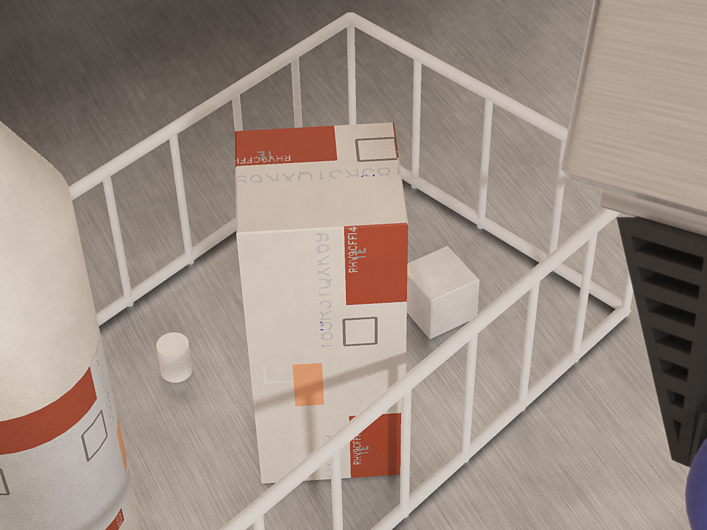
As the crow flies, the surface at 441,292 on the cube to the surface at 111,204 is 19 cm.
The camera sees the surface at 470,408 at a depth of 73 cm.
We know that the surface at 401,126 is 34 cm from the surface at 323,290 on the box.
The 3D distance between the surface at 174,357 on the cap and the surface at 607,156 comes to 49 cm.
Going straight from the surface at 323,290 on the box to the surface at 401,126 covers 34 cm.
